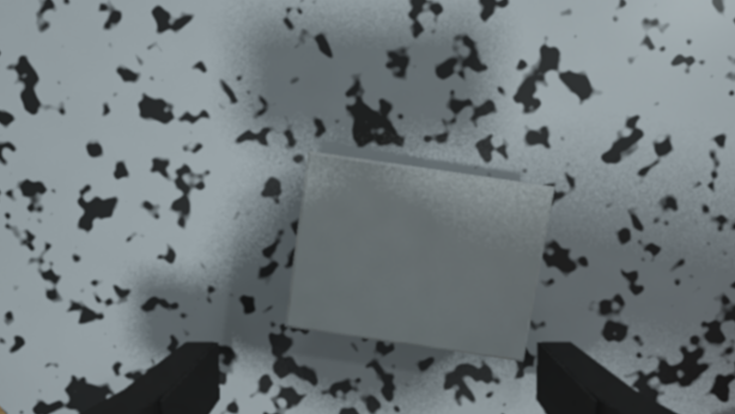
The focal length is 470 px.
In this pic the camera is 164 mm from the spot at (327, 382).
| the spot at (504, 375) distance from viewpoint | 162 mm |
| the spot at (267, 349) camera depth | 164 mm |
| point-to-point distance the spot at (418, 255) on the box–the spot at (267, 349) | 70 mm |
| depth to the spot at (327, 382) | 164 mm |
